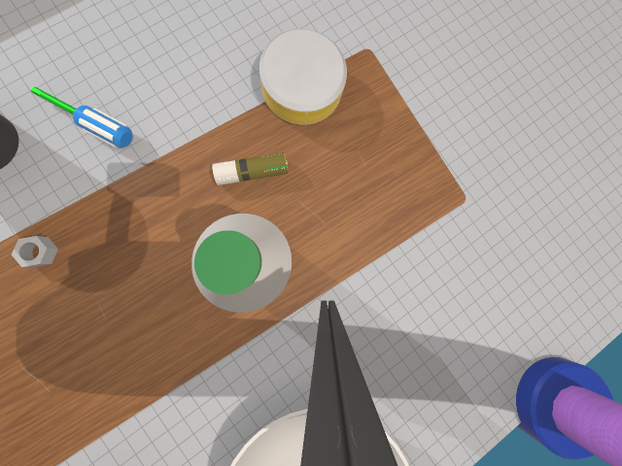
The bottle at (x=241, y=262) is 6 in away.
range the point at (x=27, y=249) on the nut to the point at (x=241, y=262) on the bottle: 11.6 in.
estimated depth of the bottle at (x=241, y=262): 6 in.
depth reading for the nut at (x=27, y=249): 11.8 in.
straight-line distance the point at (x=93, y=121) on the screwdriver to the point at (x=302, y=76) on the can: 8.8 in.
